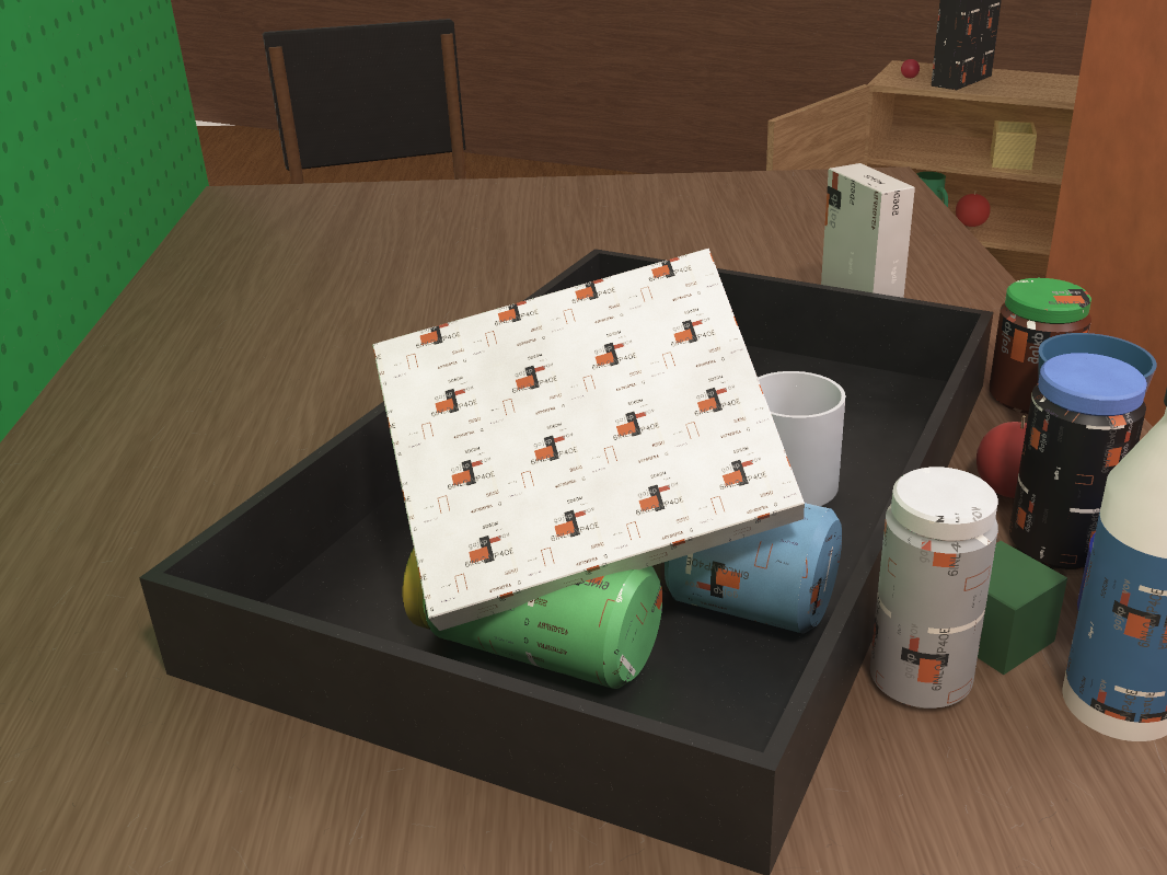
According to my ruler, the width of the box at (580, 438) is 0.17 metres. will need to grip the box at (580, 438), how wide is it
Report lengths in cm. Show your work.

True span = 17.0 cm, as given
Answer: 17.0 cm
